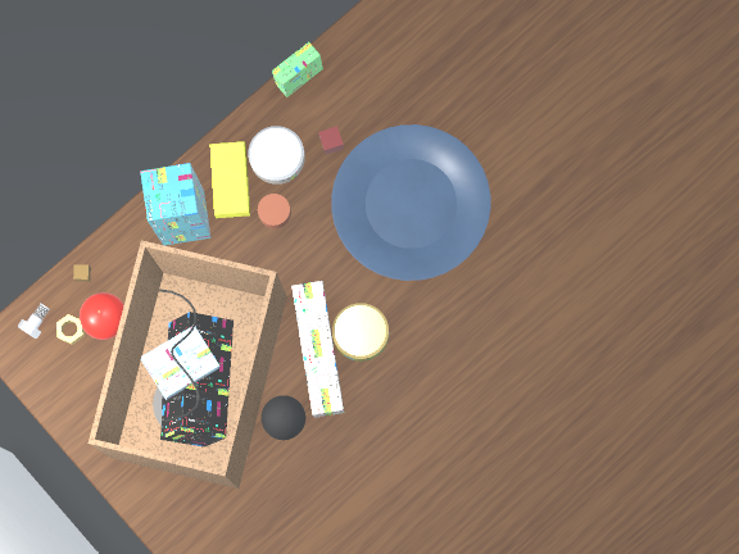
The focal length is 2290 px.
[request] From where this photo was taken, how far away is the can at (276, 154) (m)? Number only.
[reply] 3.48
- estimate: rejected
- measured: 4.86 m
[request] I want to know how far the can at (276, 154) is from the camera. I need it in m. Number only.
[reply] 4.86
